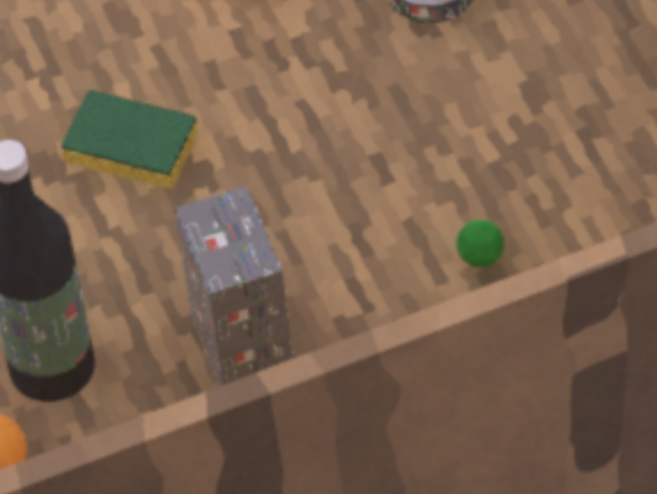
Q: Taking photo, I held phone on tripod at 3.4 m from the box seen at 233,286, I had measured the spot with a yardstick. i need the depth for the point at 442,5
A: It's 3.8 m away.
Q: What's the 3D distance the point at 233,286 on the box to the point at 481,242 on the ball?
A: Straight line: 0.3 m.
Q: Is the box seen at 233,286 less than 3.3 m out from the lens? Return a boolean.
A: false
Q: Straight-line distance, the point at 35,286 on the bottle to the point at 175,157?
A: I get 0.3 m.
